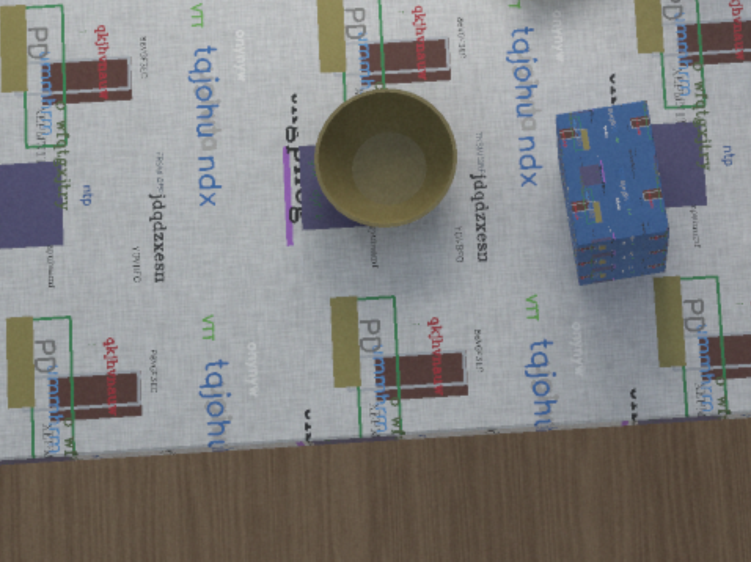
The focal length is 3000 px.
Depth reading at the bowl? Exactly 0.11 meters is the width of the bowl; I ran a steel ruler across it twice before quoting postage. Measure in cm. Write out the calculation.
Physical span = 11.0 cm (from the question)
Endpoints: (315, 157), (456, 157)
Span in pixels = 456 - 315 = 141 px
Depth = focal length * physical span / span in pixels = 3000 * 11.0 / 141 = 234.0 cm
